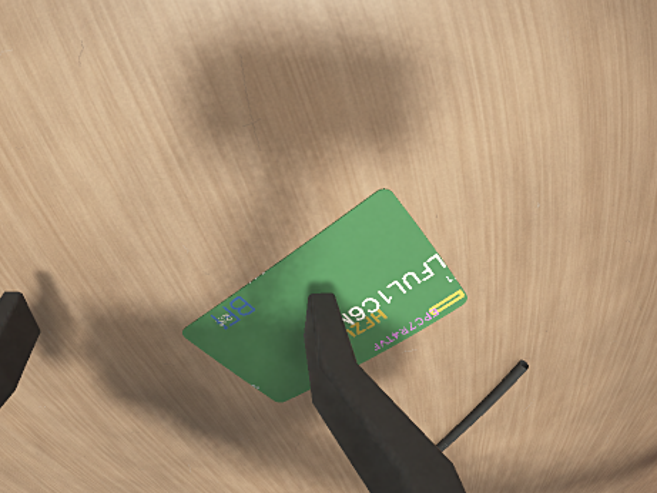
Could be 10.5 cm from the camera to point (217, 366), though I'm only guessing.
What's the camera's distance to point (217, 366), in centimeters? About 14.4 cm
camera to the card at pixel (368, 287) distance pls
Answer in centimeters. About 12.6 cm
